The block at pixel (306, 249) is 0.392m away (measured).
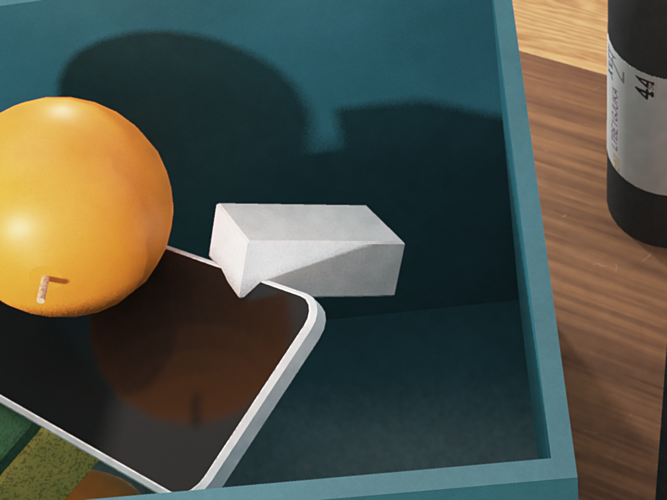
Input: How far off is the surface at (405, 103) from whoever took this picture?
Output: 0.456m
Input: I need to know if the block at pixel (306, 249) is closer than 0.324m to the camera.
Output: no
